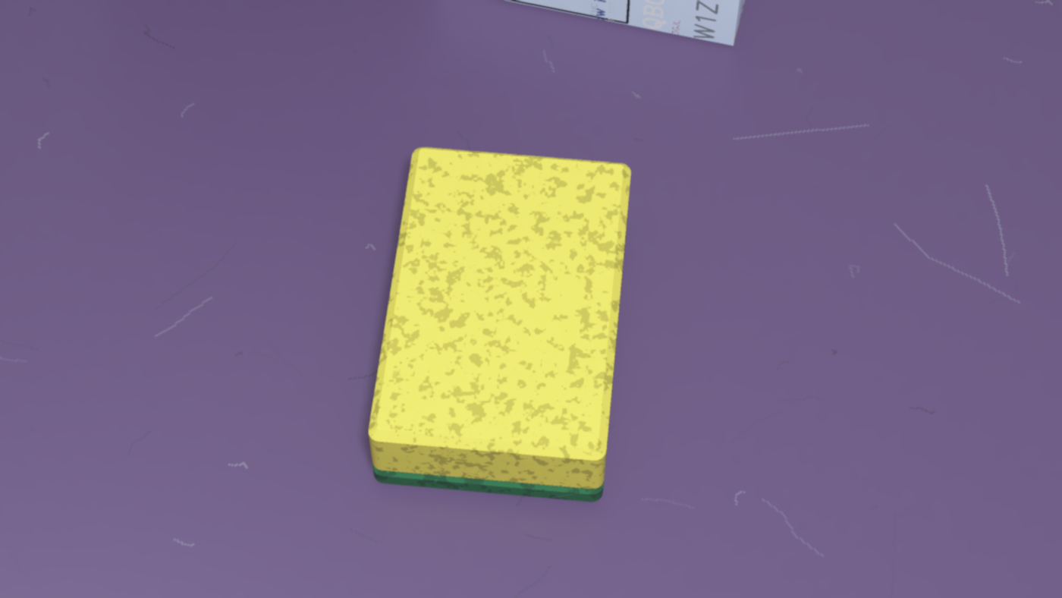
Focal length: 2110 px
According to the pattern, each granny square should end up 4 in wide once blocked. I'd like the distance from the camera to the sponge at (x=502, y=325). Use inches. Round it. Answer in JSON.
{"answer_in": 21}
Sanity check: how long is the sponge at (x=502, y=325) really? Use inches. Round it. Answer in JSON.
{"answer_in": 4}
